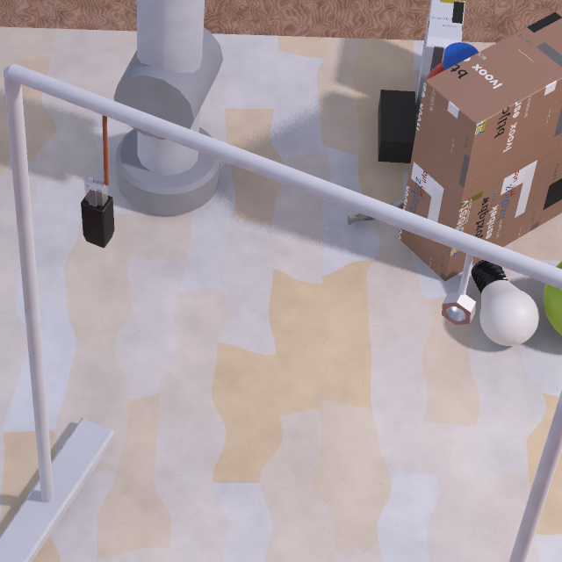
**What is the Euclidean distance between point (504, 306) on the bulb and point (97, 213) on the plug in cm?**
~50.1 centimetres.

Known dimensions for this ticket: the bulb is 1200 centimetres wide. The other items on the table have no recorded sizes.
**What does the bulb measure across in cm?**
Roughly 4.1 centimetres. The 1200 centimetres figure must have the wrong number or unit.

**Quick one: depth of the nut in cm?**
~93.2 centimetres.

